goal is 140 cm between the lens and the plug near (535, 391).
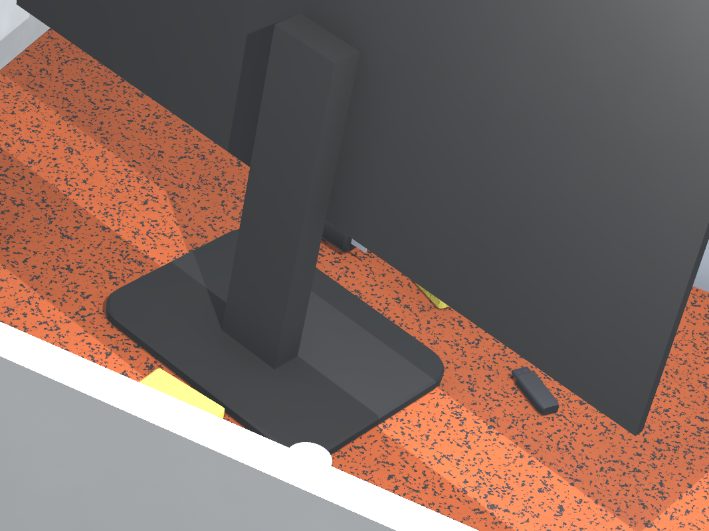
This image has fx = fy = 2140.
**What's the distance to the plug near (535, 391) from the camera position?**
160 cm

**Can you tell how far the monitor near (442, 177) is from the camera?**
142 cm

